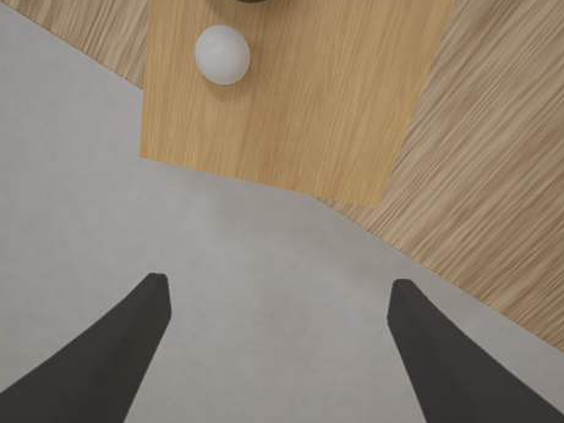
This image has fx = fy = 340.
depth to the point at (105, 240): 1.27 metres.
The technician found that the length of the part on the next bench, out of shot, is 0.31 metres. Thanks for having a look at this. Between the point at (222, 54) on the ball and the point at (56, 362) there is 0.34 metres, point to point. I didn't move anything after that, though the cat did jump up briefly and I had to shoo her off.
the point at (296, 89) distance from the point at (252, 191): 0.87 metres.
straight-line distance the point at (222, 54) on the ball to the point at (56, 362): 0.34 metres.
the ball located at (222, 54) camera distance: 0.35 metres.
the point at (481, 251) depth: 0.52 metres.
